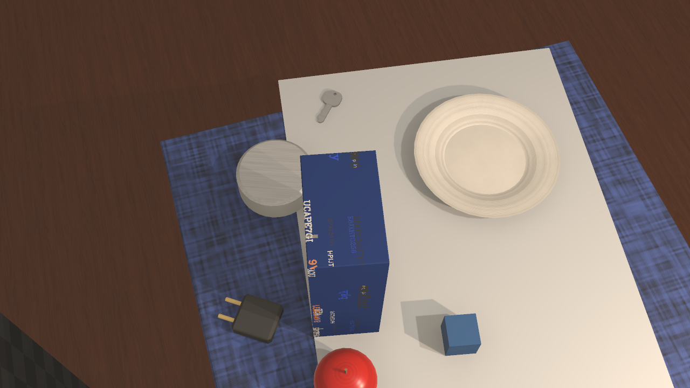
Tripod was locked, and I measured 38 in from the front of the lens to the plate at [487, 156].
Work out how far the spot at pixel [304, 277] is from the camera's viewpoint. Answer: 35 in
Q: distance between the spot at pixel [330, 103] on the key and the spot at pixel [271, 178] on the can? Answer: 6.3 in
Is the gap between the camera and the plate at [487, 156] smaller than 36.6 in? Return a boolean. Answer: false
